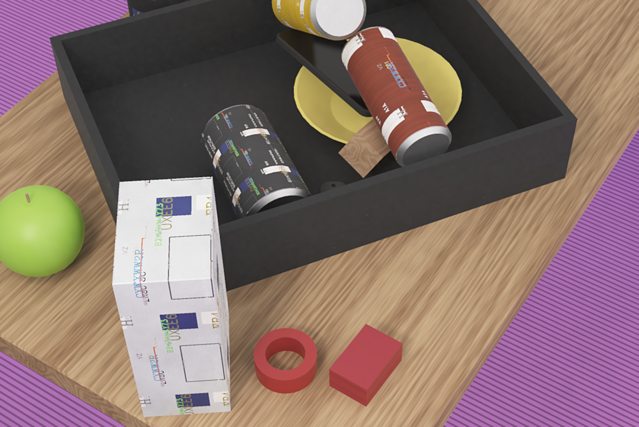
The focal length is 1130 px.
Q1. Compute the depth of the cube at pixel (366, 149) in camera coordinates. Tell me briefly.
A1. The range from the camera to the cube at pixel (366, 149) is 1.001 meters.

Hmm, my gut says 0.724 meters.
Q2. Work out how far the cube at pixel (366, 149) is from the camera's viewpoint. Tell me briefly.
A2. Seen from the camera, the cube at pixel (366, 149) lies at a depth of 1.001 meters.

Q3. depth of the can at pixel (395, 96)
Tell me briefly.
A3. Measured from the camera, the can at pixel (395, 96) is 0.983 meters away.

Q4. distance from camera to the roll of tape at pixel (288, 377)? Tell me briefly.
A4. The distance between the lens and the roll of tape at pixel (288, 377) is 0.881 meters.

